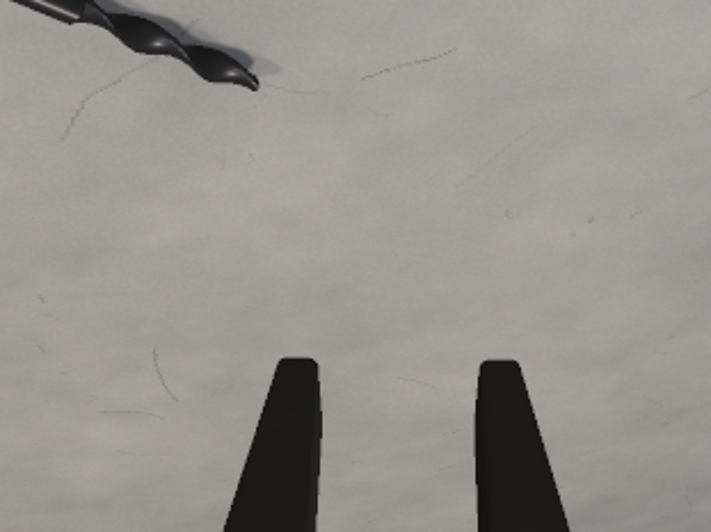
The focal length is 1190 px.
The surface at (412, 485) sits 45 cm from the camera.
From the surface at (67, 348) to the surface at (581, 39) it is 16 cm.
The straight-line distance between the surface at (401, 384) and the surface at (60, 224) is 14 cm.
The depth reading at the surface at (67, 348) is 32 cm.
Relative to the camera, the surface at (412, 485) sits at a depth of 45 cm.
